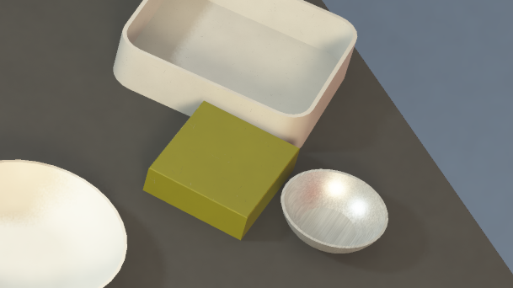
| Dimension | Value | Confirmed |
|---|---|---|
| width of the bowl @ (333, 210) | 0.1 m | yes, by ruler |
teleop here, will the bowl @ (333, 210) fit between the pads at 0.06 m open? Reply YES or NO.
NO.
